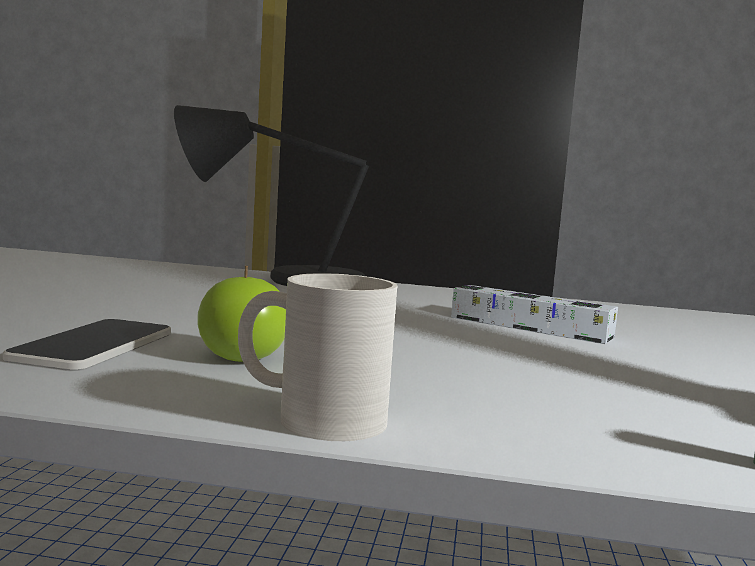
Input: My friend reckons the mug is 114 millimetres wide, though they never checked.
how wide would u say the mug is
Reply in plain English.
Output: The physical width of the mug comes out to 106 millimetres.
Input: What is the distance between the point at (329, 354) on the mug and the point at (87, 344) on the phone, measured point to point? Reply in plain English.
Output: Taking depth into account, the point at (329, 354) on the mug and the point at (87, 344) on the phone are 269 millimetres apart.
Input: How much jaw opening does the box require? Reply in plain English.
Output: The physical width of the box comes out to 42 millimetres.
